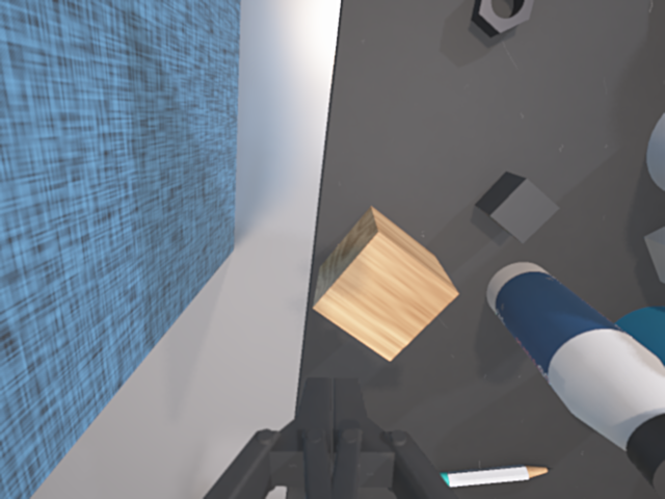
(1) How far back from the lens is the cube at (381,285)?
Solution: 19.2 cm.
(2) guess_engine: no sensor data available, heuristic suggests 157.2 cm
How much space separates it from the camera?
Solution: 19.2 cm.
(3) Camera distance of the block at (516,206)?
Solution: 20.4 cm.
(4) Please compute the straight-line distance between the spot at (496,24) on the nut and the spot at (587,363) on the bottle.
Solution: 17 cm.
